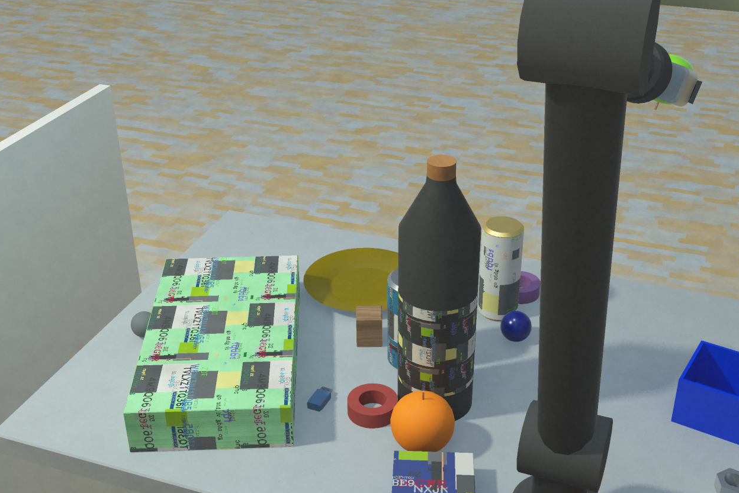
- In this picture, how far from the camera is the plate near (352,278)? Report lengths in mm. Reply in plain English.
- That's 1386 mm.
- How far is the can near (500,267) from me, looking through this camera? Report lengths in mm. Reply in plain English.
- Roughly 1250 mm.
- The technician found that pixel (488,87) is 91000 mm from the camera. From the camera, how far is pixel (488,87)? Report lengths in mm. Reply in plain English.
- I think there's been a mix-up: it looks like 4156 mm, not 91000 mm.
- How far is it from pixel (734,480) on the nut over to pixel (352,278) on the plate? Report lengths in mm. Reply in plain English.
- It comes to 582 mm.
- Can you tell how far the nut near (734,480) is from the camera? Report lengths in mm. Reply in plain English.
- I'd say 1022 mm.
